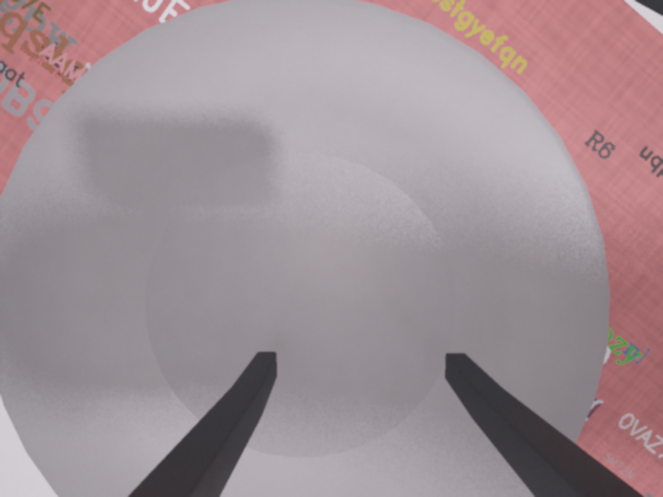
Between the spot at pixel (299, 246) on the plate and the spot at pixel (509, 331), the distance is 99 mm.
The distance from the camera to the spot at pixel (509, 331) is 141 mm.
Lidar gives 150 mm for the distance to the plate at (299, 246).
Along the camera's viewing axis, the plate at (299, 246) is 150 mm out.
